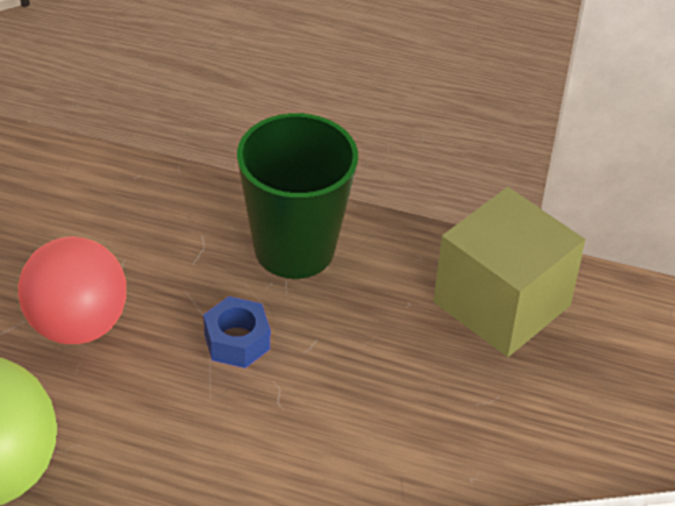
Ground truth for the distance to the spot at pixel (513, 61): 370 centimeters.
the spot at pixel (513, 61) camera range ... 370 centimeters
